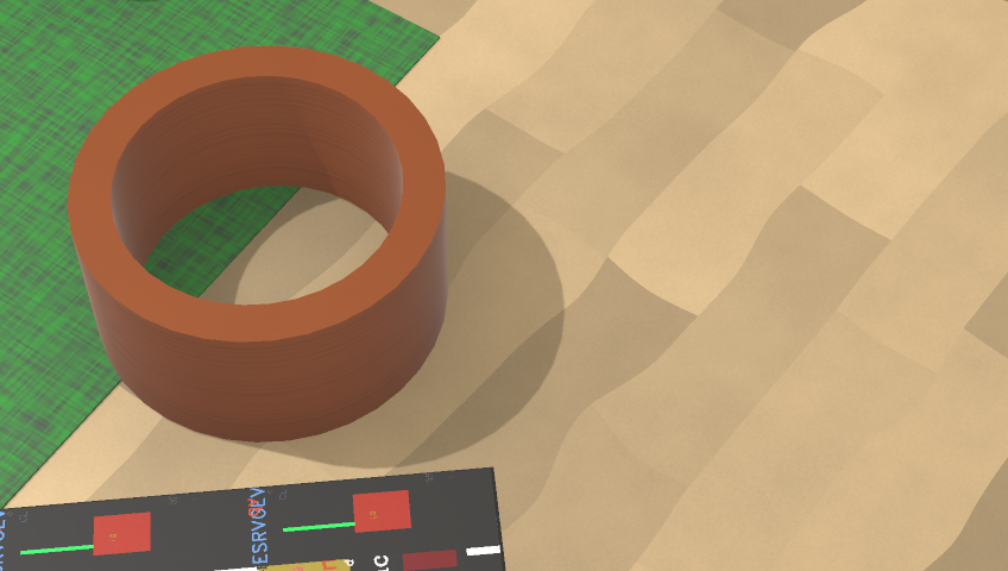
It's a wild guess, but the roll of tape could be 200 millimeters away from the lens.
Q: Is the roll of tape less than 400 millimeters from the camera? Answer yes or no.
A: no
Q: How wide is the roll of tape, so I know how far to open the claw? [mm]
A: 94 millimeters
